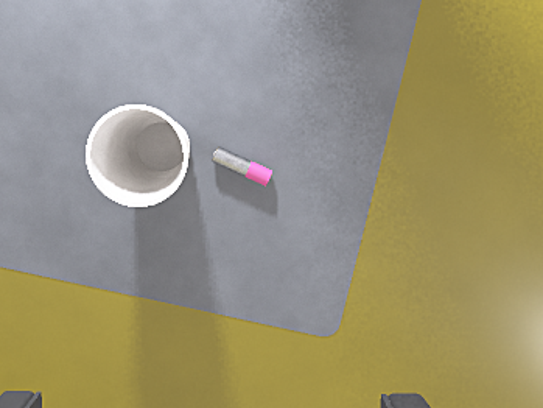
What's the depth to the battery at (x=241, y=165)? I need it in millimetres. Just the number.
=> 393
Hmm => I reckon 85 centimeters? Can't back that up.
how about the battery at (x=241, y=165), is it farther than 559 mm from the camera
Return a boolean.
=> false
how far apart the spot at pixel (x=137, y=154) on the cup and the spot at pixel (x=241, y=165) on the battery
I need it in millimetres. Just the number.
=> 89
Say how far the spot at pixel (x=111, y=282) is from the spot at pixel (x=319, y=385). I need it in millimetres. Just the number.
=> 210
